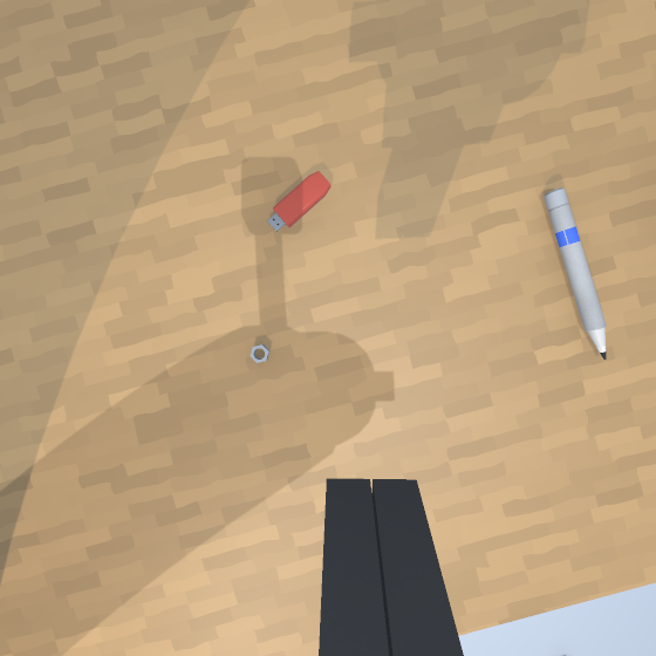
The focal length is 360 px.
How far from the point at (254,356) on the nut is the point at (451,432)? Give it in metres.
0.12 m

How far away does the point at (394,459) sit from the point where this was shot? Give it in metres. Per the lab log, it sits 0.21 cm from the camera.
I think there's been a mix-up: it looks like 0.21 m, not 0.21 cm.

